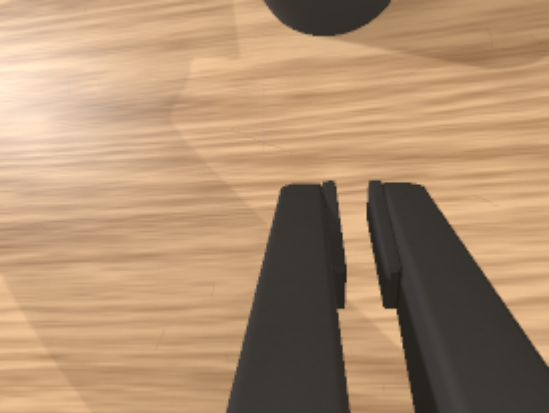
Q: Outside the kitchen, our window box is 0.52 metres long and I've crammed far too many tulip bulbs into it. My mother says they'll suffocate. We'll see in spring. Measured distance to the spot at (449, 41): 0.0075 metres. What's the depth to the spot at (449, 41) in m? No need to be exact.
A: Roughly 0.35 metres. The 0.0075 metres figure must have the wrong number or unit.
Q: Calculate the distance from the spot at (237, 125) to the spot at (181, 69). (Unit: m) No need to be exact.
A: approx. 0.05 metres
